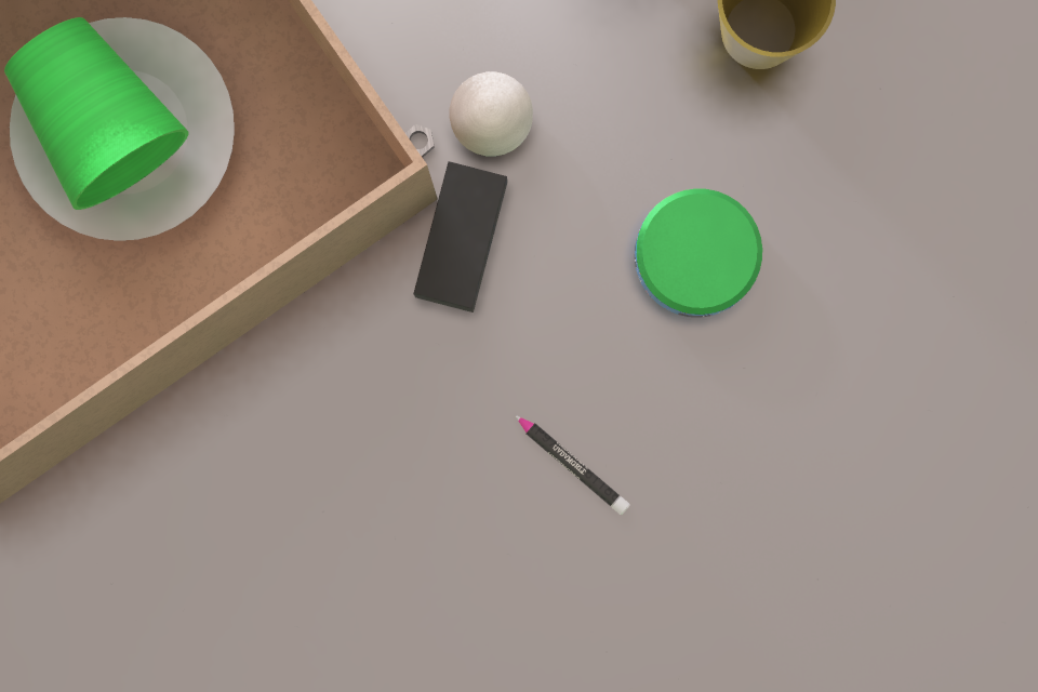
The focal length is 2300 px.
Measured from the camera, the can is 1.54 m away.
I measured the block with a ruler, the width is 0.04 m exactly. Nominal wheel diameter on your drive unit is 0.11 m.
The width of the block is 0.04 m.
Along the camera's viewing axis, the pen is 1.5 m out.
